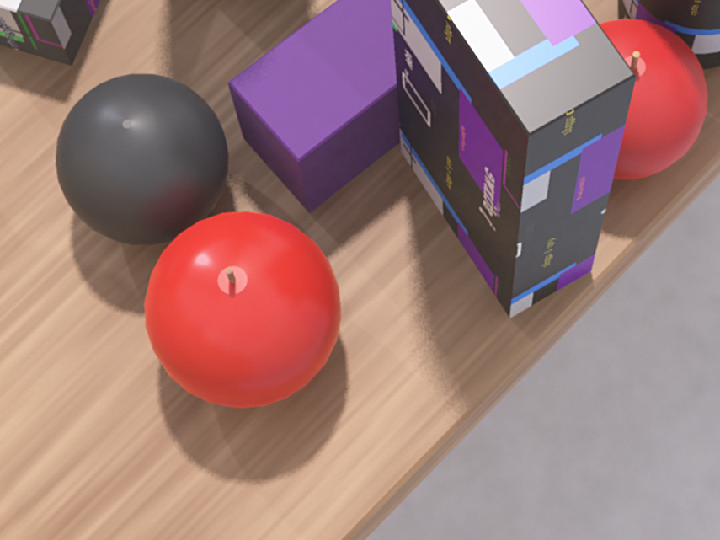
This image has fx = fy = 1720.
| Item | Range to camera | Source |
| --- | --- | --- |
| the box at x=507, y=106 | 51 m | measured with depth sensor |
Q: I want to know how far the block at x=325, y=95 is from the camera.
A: 64.9cm
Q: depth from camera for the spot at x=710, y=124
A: 69.5cm
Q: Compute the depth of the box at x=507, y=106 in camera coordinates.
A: Roughly 51.1cm. The 51 m figure must have the wrong number or unit.
